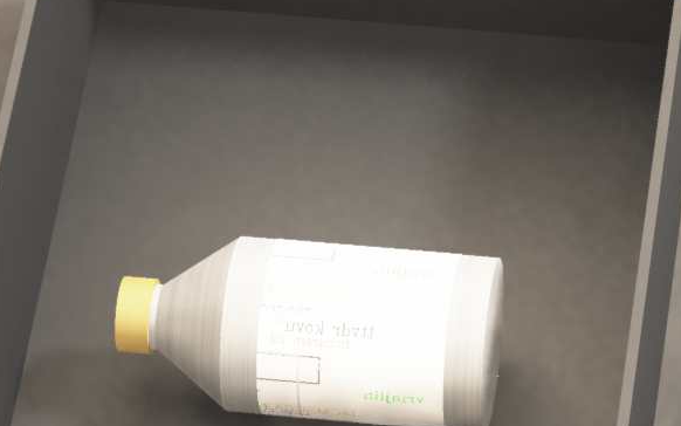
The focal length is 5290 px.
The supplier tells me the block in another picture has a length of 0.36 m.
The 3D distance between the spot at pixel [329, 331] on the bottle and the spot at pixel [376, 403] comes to 0.03 m.
